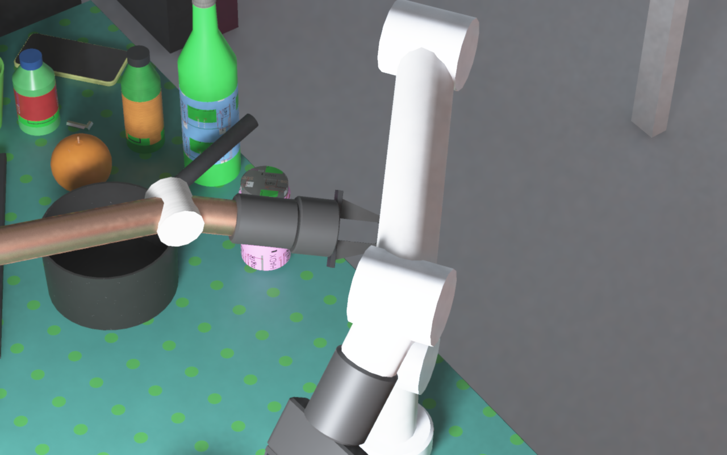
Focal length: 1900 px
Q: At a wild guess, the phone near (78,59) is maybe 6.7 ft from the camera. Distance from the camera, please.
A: Roughly 8.9 ft from the viewpoint.
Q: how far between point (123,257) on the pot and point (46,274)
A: Looks like 0.4 ft.
